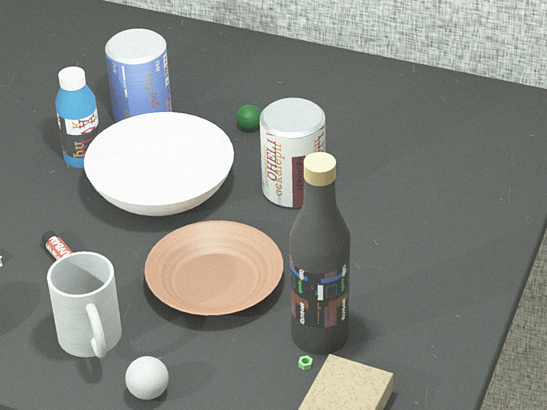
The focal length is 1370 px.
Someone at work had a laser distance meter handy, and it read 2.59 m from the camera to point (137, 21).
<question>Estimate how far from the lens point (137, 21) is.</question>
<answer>2.59 m</answer>
